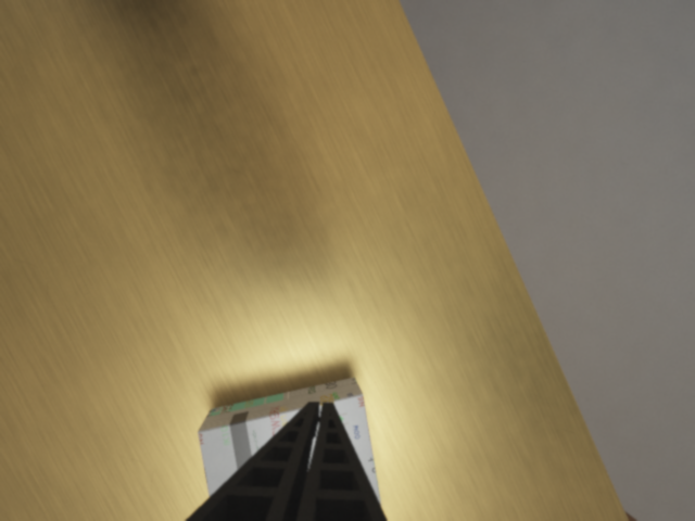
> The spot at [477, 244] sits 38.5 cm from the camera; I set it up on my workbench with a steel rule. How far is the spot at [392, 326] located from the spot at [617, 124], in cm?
58.6
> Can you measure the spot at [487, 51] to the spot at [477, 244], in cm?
66.2
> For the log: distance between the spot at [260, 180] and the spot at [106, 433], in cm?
28.6
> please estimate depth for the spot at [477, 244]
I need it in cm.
38.5
